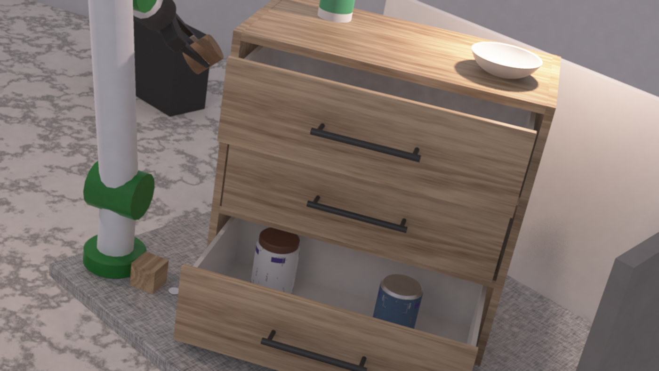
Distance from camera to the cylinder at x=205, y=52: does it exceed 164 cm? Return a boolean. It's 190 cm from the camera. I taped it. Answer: true
